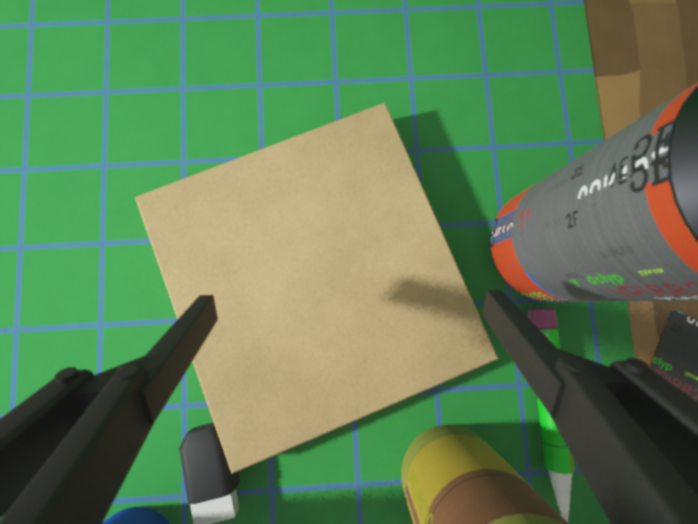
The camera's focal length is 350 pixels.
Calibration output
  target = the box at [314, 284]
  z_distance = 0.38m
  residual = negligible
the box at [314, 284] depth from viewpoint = 0.38m
